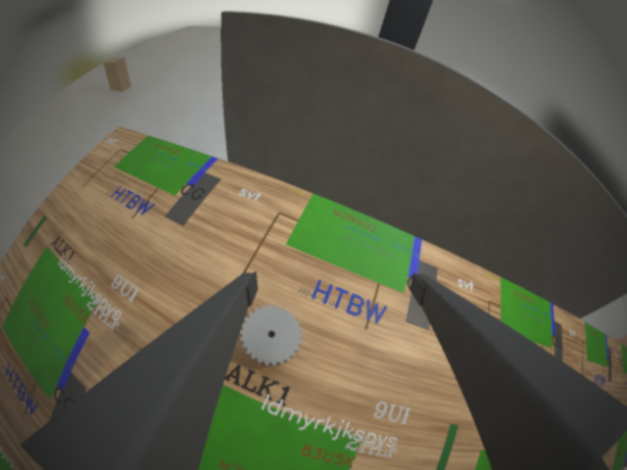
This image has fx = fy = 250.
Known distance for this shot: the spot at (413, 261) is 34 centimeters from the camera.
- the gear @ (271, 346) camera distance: 23 centimeters.
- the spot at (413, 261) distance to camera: 34 centimeters.
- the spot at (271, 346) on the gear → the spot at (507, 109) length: 72 centimeters.
